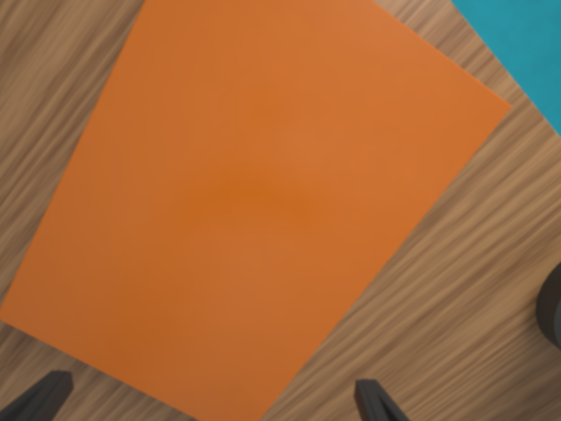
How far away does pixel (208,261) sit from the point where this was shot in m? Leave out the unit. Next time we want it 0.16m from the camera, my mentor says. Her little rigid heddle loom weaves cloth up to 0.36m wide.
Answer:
0.18
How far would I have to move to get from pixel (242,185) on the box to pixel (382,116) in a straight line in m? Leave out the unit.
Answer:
0.07
